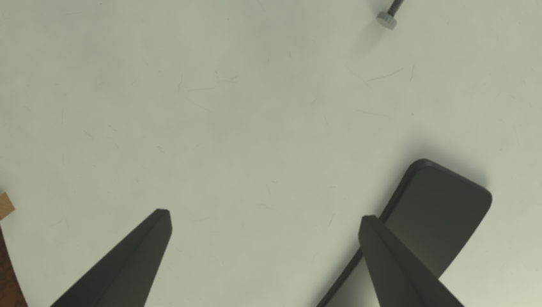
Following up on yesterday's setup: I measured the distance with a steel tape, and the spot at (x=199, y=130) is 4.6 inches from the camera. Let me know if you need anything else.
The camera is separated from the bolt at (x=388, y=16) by 3.5 inches.
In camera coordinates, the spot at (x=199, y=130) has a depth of 4.6 inches.
